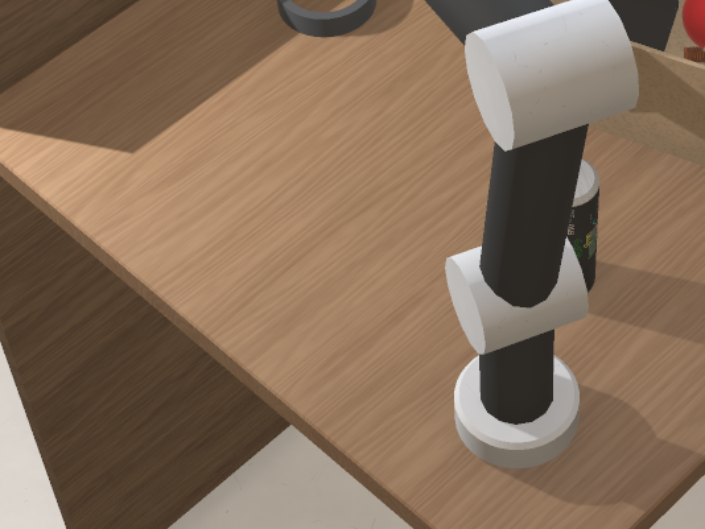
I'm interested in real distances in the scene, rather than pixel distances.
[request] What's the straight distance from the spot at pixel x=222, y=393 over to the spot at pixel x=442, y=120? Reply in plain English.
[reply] The spot at pixel x=222, y=393 and the spot at pixel x=442, y=120 are 801 millimetres apart.
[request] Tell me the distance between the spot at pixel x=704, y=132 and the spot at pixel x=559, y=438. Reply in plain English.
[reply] In the real scene, the spot at pixel x=704, y=132 and the spot at pixel x=559, y=438 are separated by 325 millimetres, point to point.
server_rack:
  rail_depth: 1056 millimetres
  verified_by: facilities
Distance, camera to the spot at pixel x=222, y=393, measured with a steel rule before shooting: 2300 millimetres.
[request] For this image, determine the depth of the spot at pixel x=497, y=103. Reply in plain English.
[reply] The distance between the lens and the spot at pixel x=497, y=103 is 1081 millimetres.
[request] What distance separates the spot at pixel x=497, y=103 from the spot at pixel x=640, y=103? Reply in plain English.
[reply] The segment joining the spot at pixel x=497, y=103 and the spot at pixel x=640, y=103 has a length of 517 millimetres.
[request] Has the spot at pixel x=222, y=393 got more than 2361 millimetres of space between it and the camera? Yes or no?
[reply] No
